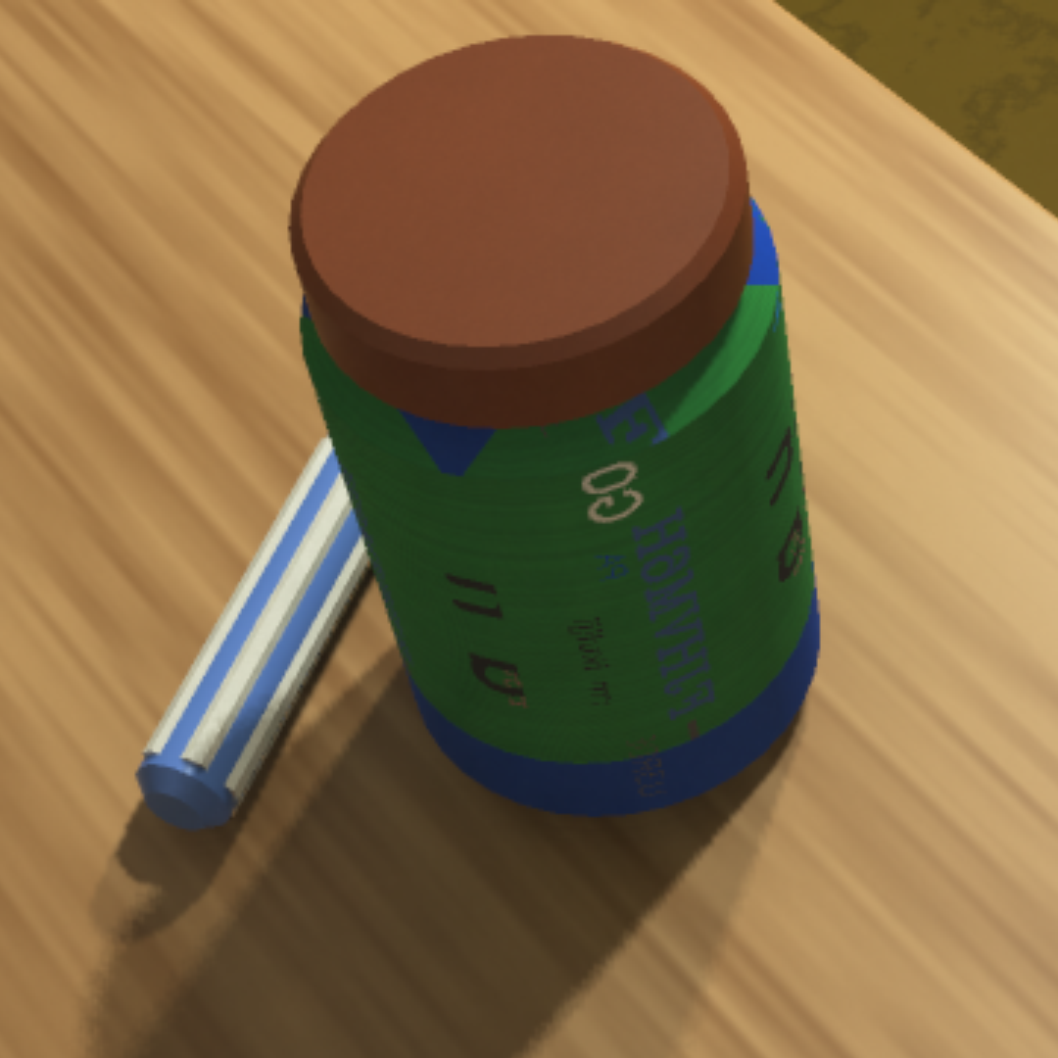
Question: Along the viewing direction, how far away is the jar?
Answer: 35 centimetres

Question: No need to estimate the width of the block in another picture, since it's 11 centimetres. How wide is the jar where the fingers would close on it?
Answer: 6 centimetres

